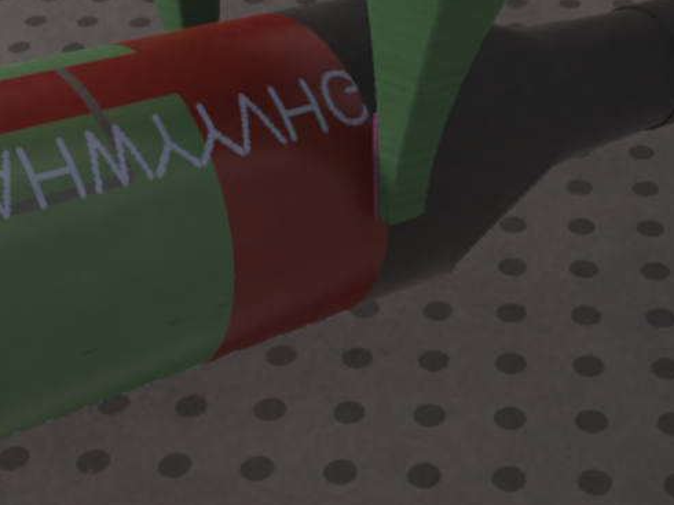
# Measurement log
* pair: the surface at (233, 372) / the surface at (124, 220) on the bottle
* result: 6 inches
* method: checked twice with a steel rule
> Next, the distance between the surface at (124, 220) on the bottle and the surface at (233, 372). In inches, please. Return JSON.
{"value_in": 6}
